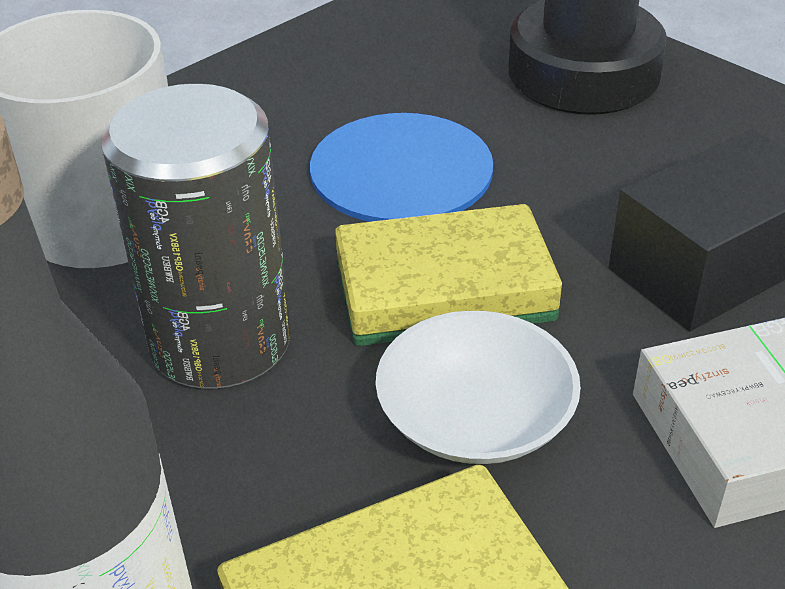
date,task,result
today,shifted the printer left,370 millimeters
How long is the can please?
About 132 millimeters

